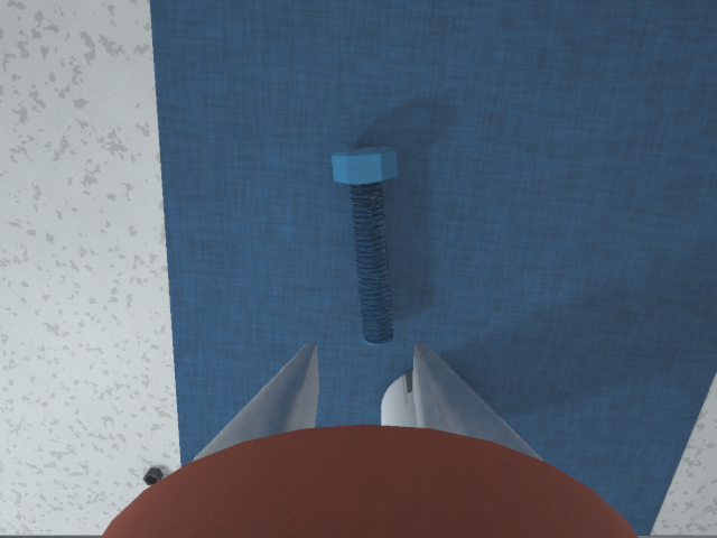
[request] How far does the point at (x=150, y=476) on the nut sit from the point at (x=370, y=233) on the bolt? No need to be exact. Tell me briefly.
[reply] 0.21 metres or so.
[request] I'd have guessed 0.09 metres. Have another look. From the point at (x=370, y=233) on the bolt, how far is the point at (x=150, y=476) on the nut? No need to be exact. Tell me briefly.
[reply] ~0.21 metres
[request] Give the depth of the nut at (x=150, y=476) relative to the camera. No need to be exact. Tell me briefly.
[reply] About 0.27 metres from the camera.
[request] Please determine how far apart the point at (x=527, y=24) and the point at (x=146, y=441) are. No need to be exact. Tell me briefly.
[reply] Straight line: 0.3 metres.
